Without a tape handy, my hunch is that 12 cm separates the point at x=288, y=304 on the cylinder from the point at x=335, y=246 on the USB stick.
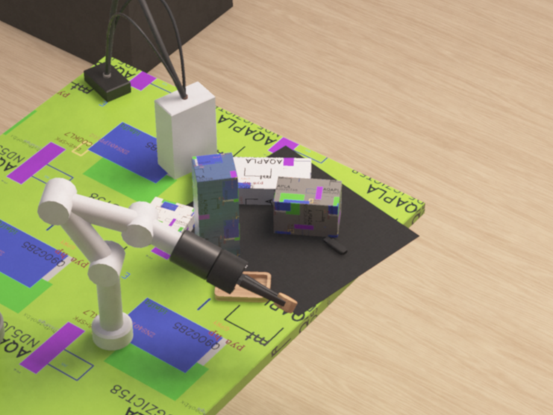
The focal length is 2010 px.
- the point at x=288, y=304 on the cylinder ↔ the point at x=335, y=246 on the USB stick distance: 31 cm
